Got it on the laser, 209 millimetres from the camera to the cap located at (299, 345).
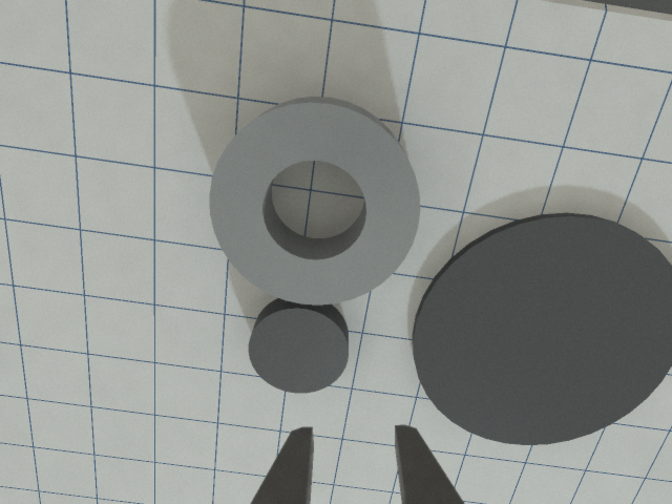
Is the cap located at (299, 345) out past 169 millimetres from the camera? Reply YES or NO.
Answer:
YES
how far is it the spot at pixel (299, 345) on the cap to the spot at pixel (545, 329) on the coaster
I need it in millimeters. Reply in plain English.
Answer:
Taking depth into account, the spot at pixel (299, 345) on the cap and the spot at pixel (545, 329) on the coaster are 106 millimetres apart.
